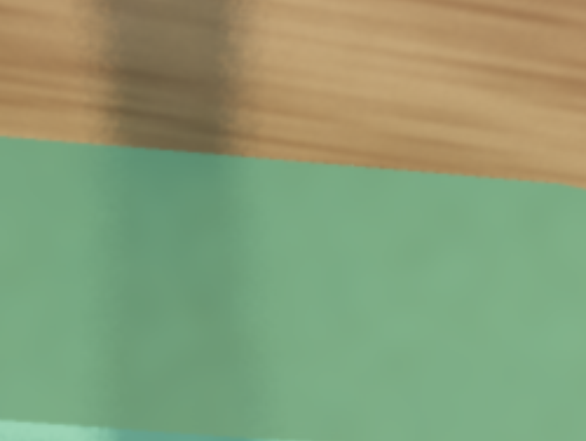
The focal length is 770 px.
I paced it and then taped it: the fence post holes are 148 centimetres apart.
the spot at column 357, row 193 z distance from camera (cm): 9
